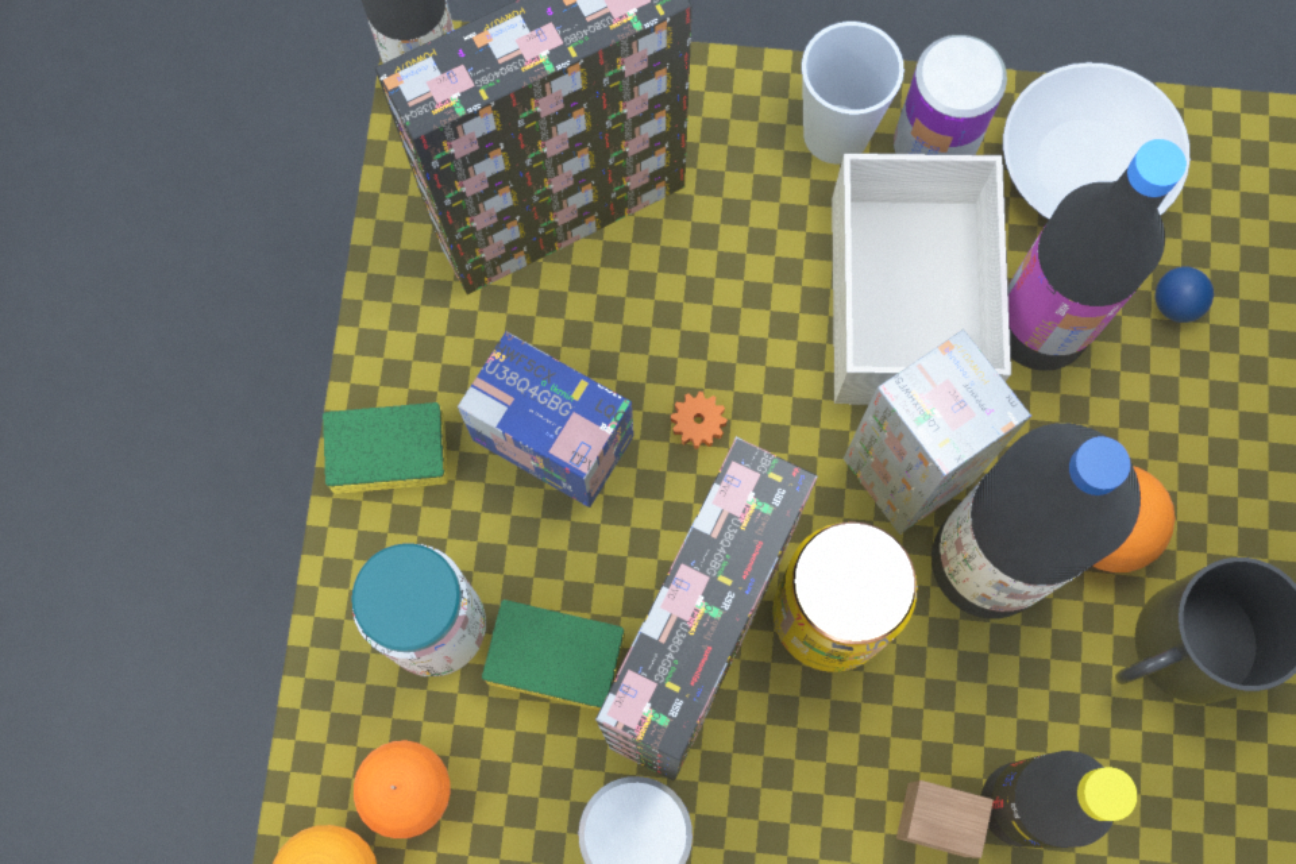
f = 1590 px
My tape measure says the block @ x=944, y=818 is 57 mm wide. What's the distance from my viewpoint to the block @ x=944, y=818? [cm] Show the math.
Physical span = 5.7 cm, as given
Edge pixels: (904, 808), (986, 830)
Span in the image = √((986 − 904)² + (830 − 808)²) = 85 px
Distance from the camera = focal length × physical span ÷ span in the image = 1590 × 5.7 ÷ 85 = 106.6 cm
